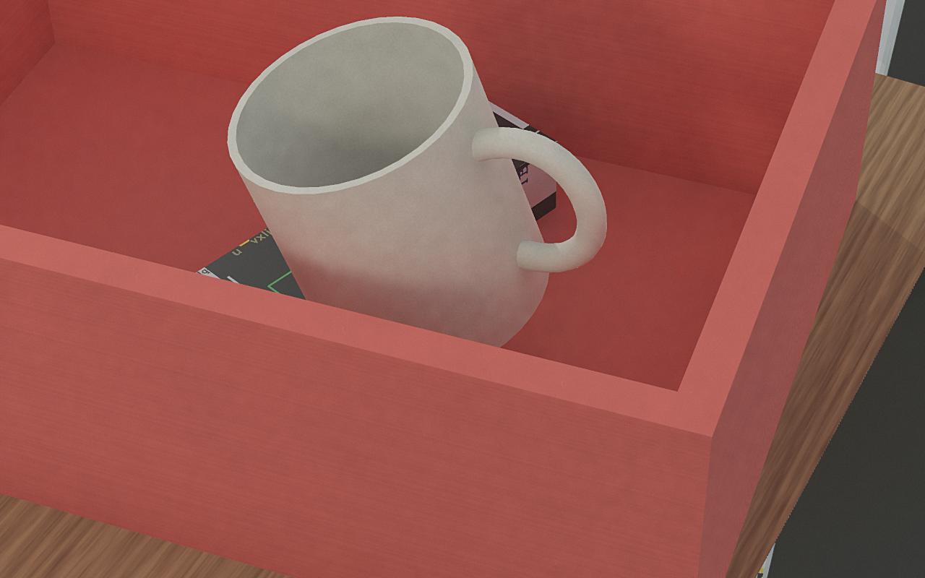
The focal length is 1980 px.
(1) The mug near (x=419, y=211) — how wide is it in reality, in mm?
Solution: 124 millimeters.
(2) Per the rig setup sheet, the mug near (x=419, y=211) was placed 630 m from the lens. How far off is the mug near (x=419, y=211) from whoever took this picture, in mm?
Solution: That 630 m doesn't fit this picture. I'd estimate 630 millimeters.
